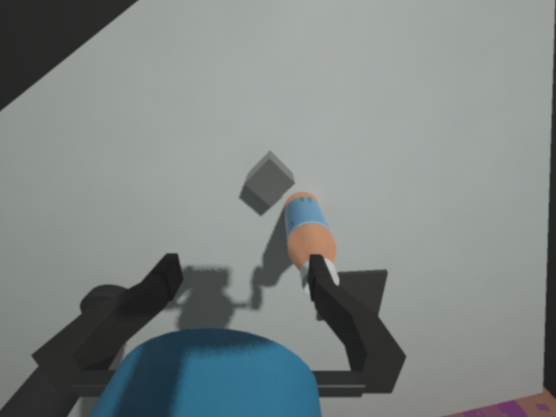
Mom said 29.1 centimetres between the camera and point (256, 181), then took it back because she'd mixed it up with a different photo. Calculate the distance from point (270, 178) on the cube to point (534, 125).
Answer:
31.1 centimetres.
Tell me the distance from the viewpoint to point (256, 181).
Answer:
24 centimetres.
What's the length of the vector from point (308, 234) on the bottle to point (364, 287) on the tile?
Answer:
21.7 centimetres.
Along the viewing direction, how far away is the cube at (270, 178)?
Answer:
23.9 centimetres.
